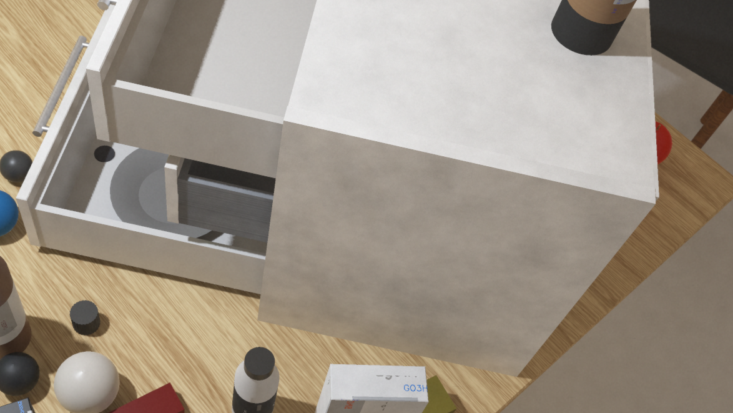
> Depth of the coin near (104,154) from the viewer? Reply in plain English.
107 cm or so.
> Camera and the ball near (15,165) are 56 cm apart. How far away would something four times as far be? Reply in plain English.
That would be 224 cm.
